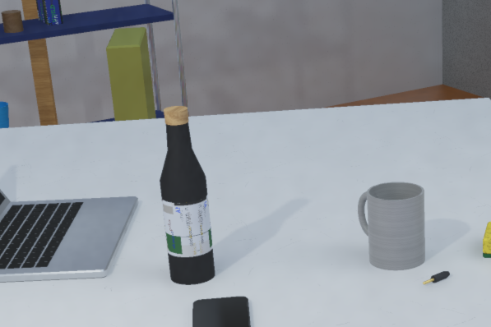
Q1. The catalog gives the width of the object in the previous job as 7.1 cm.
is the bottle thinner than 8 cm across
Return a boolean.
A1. True

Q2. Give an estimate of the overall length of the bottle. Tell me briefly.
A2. Around 24 cm long.

